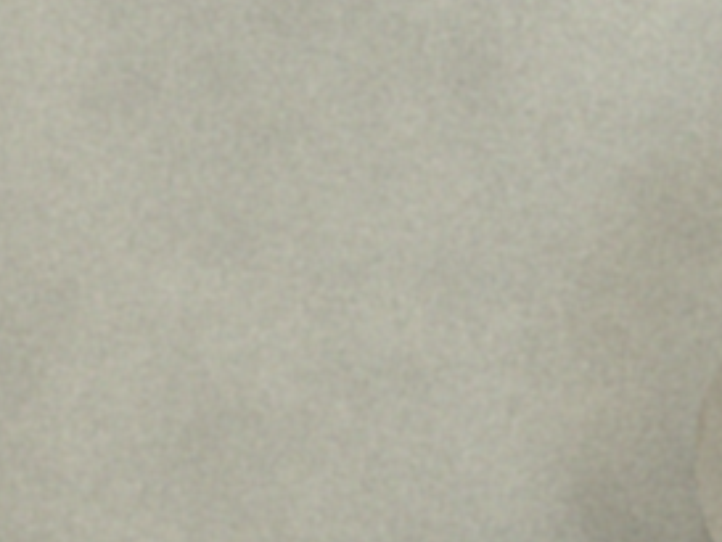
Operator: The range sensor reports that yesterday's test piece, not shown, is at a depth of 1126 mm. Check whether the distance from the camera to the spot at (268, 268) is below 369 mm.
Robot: Yes.
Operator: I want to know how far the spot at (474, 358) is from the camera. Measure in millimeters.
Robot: 185
